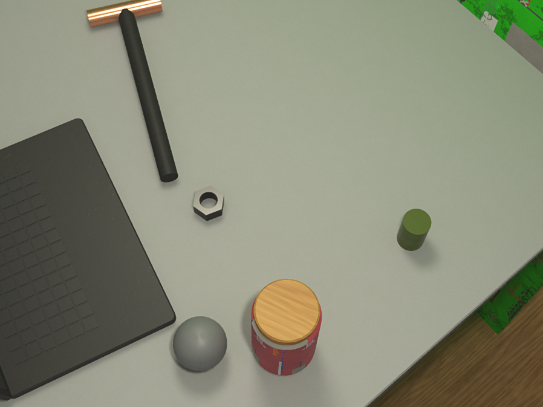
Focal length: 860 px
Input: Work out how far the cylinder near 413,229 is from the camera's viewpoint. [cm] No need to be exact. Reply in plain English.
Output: Its depth is about 110 centimetres.
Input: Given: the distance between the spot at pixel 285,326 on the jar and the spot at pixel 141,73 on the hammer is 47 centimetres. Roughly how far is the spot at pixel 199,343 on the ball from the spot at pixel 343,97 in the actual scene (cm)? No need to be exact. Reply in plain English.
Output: Straight line: 43 centimetres.
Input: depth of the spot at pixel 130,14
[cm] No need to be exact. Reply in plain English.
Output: That's 127 centimetres.
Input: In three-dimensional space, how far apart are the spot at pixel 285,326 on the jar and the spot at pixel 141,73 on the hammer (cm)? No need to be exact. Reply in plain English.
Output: 47 centimetres
